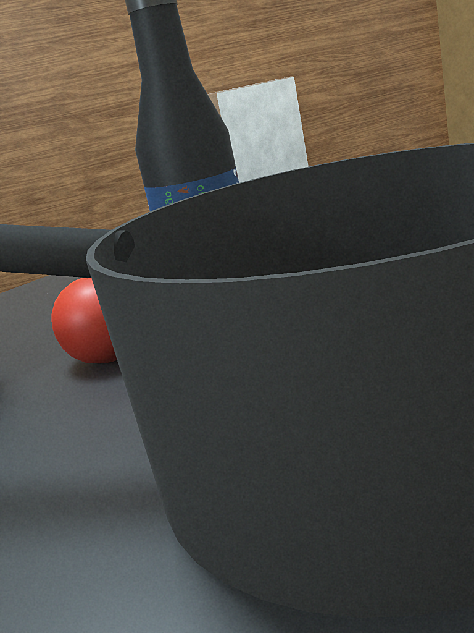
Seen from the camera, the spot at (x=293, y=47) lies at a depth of 2832mm.
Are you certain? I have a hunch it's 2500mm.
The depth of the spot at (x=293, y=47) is 2832mm.
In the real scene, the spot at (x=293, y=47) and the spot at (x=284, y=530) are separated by 2916mm, point to point.
